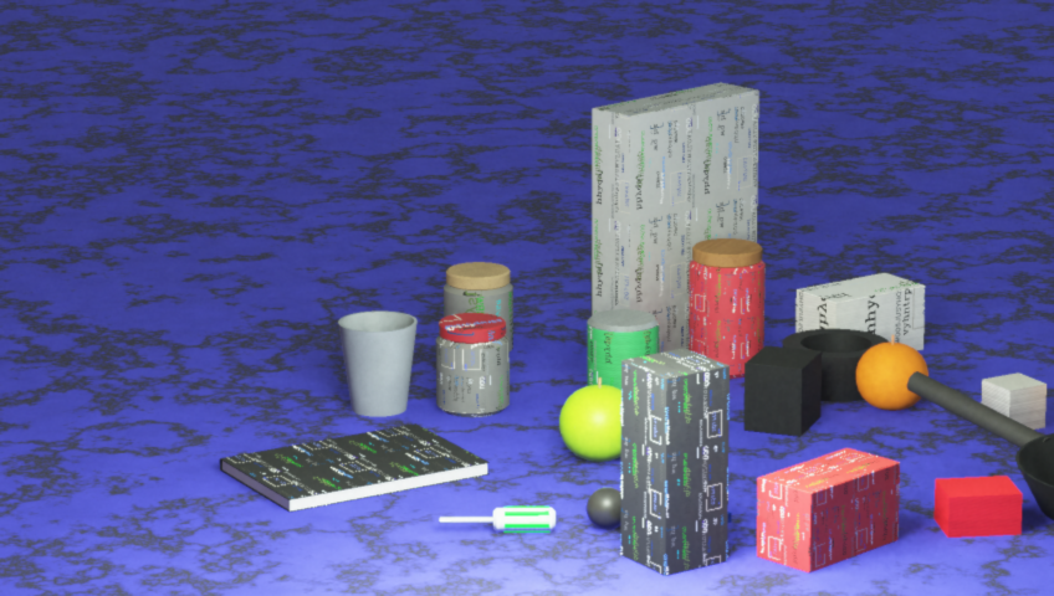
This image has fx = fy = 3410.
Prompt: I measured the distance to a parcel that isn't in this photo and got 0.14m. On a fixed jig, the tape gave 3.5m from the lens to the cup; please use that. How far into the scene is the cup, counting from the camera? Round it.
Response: 3.5m

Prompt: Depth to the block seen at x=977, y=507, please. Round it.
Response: about 3.1m

